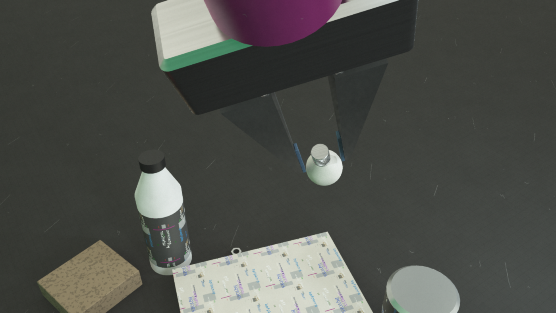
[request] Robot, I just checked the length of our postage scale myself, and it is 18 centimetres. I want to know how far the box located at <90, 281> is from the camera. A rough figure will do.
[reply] 62 centimetres
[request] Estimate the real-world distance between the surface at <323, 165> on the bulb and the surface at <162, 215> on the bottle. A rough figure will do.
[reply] 33 centimetres
